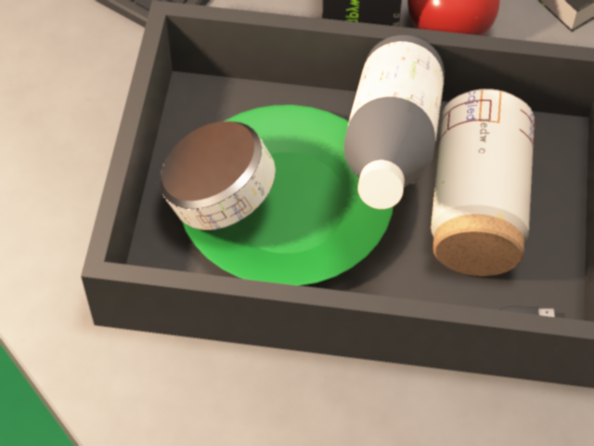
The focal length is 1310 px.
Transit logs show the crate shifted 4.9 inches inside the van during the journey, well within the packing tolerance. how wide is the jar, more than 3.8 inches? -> No.
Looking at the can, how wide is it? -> 3.2 inches.
